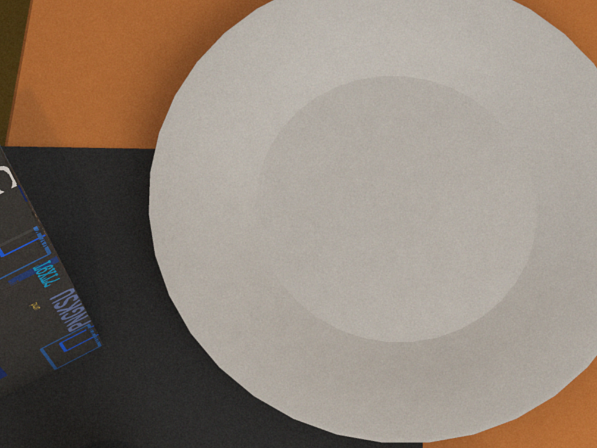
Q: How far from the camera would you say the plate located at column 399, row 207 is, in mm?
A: ~742 millimetres.
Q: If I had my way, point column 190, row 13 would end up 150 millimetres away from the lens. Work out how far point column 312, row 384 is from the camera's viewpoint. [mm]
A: ~699 millimetres.
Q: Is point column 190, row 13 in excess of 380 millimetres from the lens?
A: Yes.
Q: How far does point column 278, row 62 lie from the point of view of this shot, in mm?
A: ~759 millimetres.
